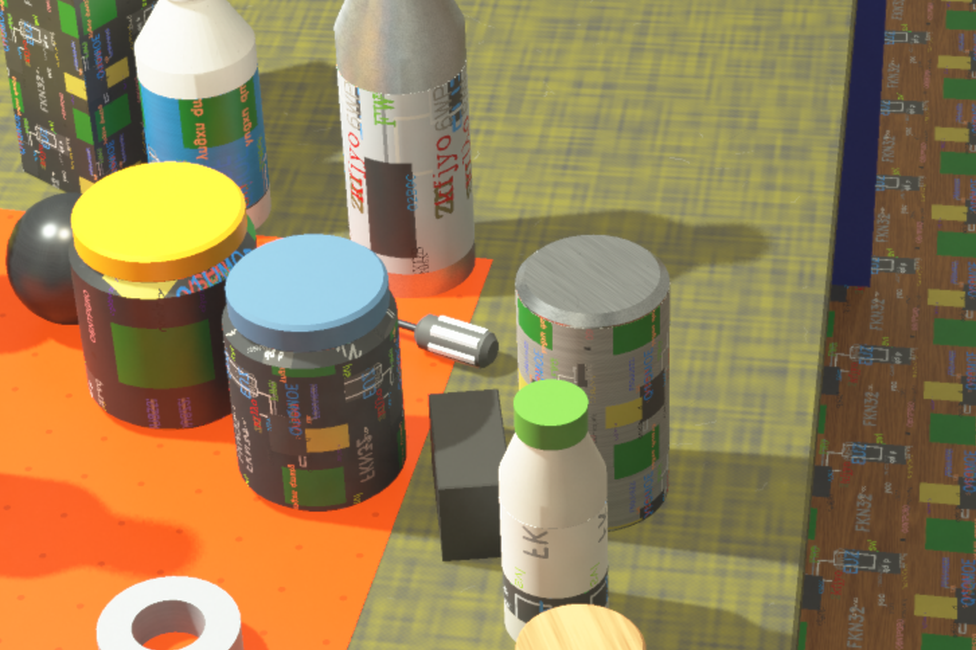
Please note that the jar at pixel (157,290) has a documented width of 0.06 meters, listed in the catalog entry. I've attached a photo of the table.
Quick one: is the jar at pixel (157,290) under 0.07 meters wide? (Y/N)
Y
